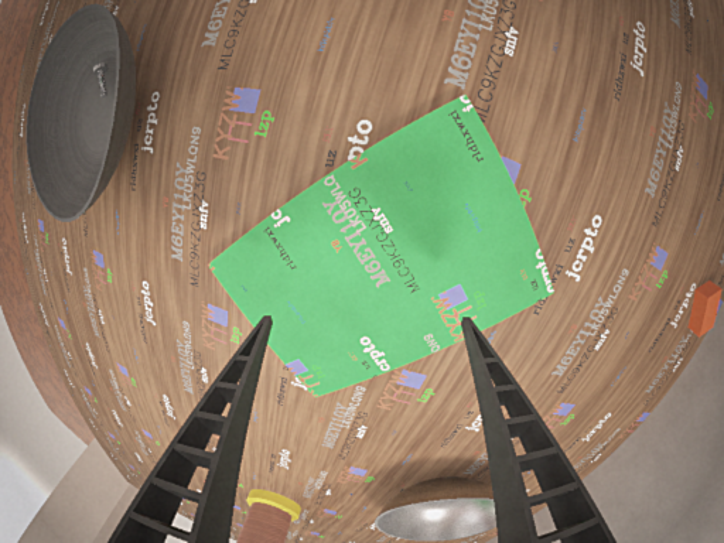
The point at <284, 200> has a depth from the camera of 182 millimeters.
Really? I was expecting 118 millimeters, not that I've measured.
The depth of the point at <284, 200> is 182 millimeters.
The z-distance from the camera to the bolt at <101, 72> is 139 millimeters.
